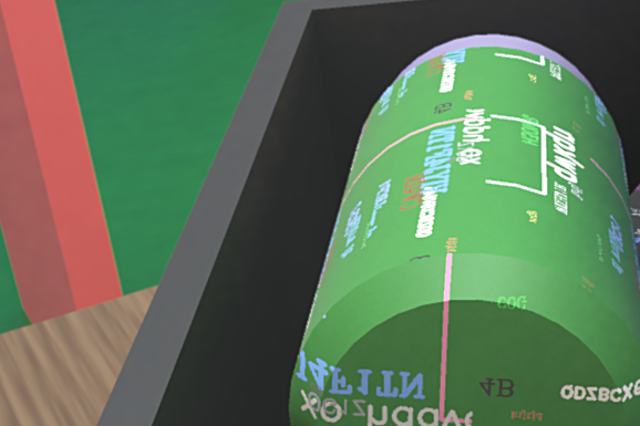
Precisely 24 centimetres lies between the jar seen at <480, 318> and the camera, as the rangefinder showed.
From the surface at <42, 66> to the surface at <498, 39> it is 112 centimetres.
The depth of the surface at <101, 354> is 49 centimetres.
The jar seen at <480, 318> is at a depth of 24 centimetres.
